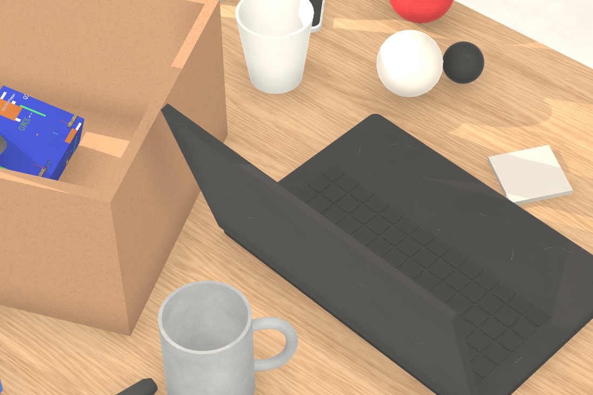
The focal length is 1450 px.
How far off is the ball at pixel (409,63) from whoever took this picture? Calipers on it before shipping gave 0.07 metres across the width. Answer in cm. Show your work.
Real span ≈ 7.0 cm (your figure)
Endpoints: (386, 87), (433, 40)
Span in the image = √((433 - 386)² + (87 - 40)²) = 66 px
Depth = focal length × real span / span in the image = 1450 × 7.0 / 66 = 153.8 cm
